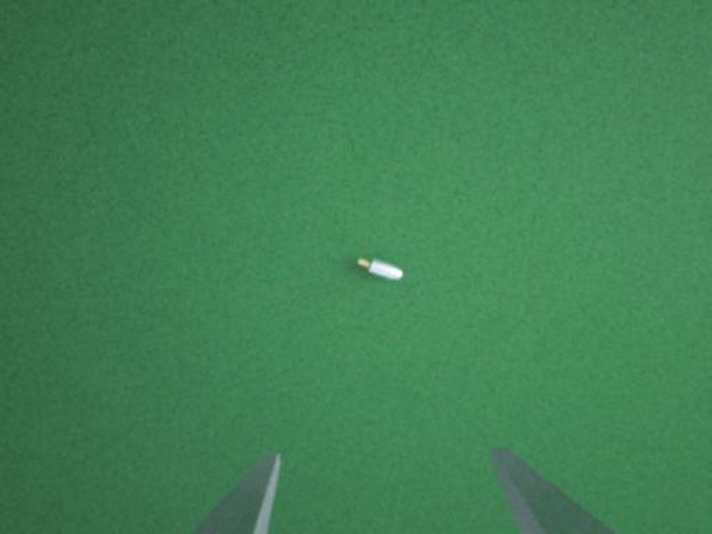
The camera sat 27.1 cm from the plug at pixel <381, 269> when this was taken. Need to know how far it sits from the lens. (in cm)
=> 27.1 cm.
